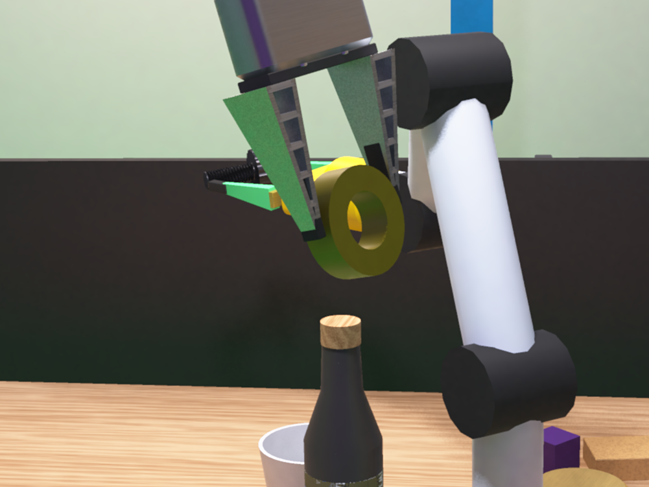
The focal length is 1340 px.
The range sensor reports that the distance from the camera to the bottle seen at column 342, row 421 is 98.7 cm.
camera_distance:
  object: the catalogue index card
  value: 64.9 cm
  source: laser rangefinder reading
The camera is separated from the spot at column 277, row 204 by 130.9 cm.
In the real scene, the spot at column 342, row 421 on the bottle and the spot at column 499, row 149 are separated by 333.3 cm, point to point.
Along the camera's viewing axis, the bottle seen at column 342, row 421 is 98.7 cm out.
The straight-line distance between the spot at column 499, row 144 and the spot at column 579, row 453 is 302.1 cm.
